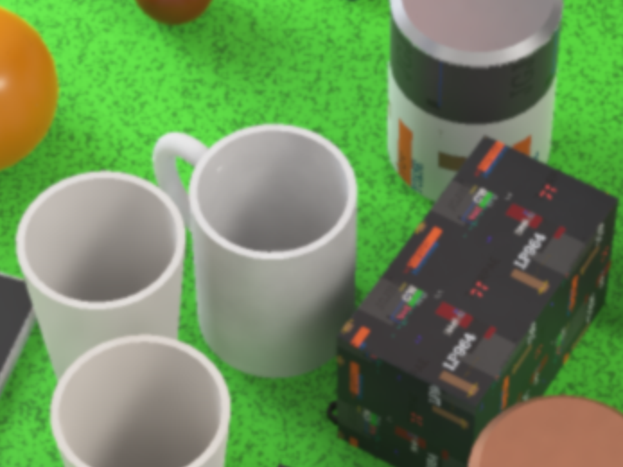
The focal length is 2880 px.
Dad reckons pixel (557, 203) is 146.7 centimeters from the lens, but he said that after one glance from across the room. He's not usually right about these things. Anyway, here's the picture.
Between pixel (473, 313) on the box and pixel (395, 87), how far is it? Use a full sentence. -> Pixel (473, 313) on the box and pixel (395, 87) are 13.5 centimeters apart.
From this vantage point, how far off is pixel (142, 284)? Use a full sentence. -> The camera is separated from pixel (142, 284) by 121.8 centimeters.
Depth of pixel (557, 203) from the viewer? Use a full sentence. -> Pixel (557, 203) is at a depth of 120.3 centimeters.
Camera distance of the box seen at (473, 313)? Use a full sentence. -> The depth of the box seen at (473, 313) is 117.2 centimeters.
